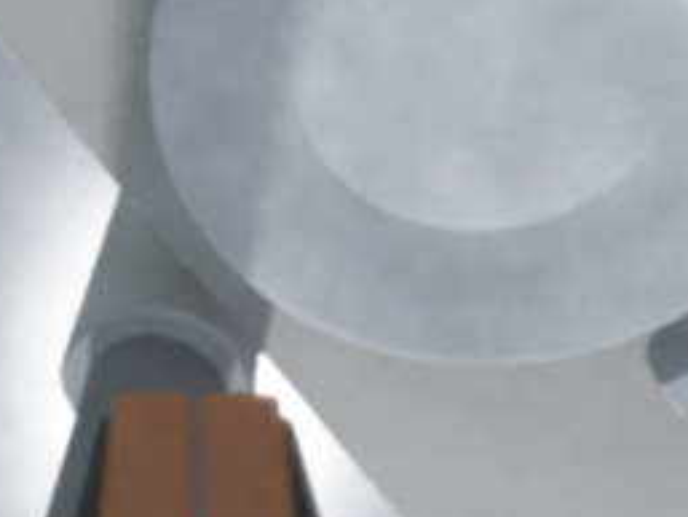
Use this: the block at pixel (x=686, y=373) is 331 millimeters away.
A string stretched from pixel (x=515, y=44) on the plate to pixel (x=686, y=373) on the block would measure 116 millimeters.
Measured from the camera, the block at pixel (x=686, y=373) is 331 millimeters away.
